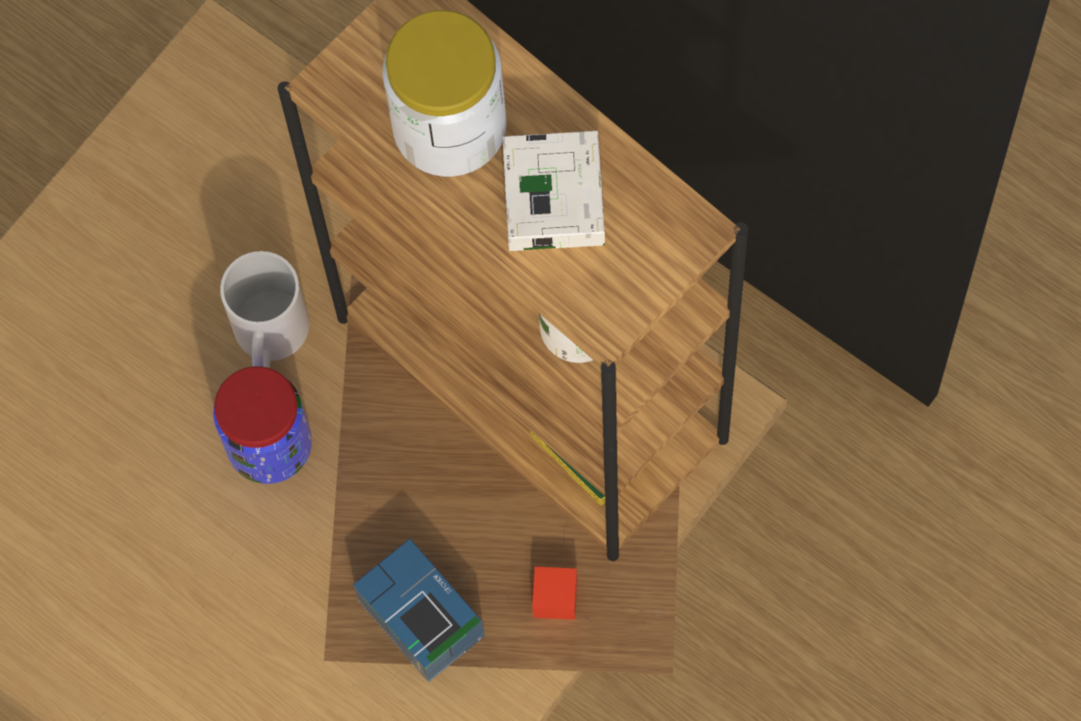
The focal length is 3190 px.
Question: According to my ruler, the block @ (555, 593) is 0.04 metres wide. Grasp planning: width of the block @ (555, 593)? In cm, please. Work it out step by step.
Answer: Real size ≈ 4.0 cm, as given
There's nothing to calculate: the width is 4.0 cm.
